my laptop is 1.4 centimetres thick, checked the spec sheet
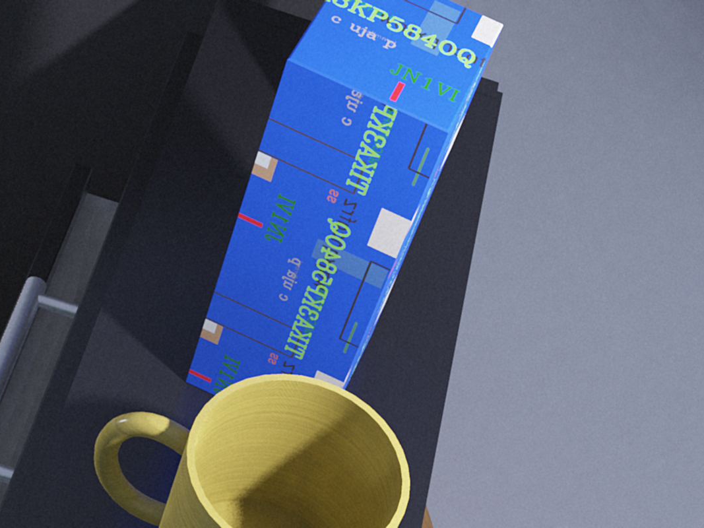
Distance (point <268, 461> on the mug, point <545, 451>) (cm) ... 162.4
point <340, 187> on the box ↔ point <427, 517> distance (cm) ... 65.5
